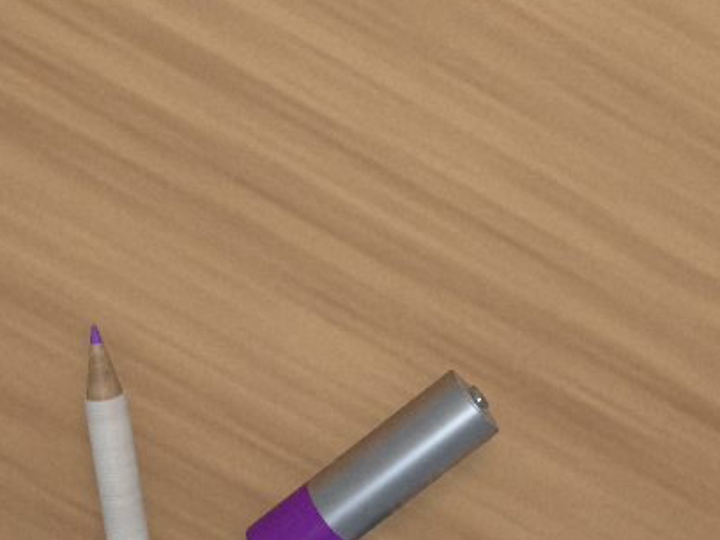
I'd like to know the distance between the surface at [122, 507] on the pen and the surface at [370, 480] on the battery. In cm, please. It's about 4.8cm.
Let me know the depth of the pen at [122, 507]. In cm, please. 20.2cm.
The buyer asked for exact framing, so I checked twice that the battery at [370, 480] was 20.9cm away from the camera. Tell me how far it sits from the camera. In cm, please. The camera is 20.9cm from the battery at [370, 480].
